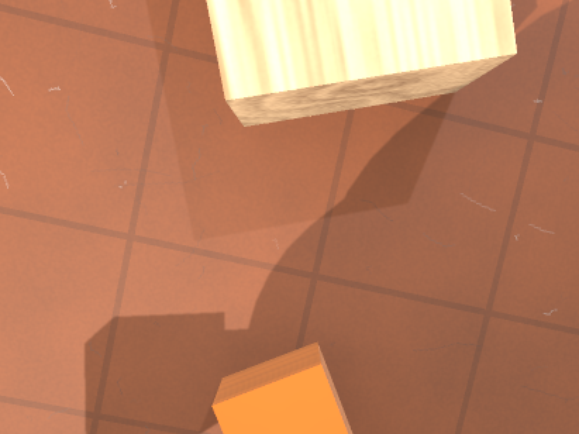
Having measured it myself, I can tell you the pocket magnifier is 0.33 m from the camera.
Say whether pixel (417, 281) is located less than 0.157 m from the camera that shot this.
yes
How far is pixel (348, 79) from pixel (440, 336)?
roughly 0.067 m
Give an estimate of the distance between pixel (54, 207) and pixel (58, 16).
roughly 0.039 m
